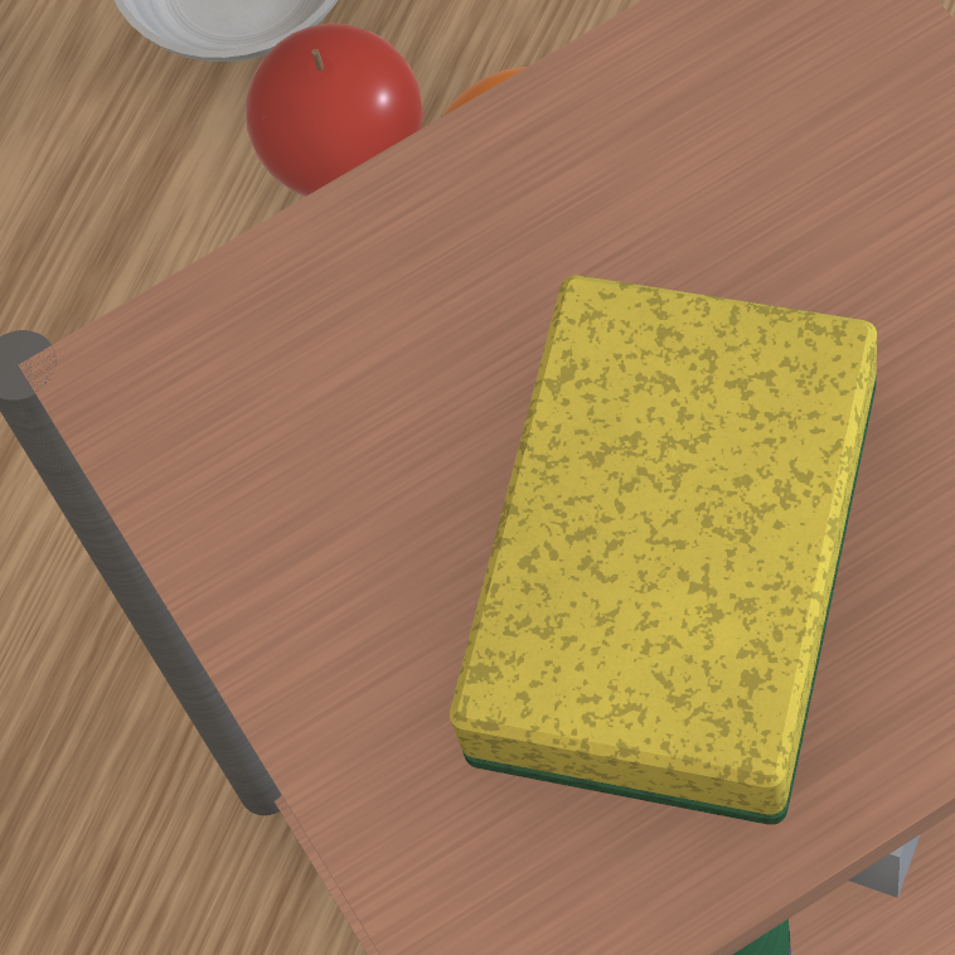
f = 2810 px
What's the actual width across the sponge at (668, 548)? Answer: I'd put it at 73 mm.
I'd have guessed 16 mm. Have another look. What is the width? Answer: 73 mm or so.
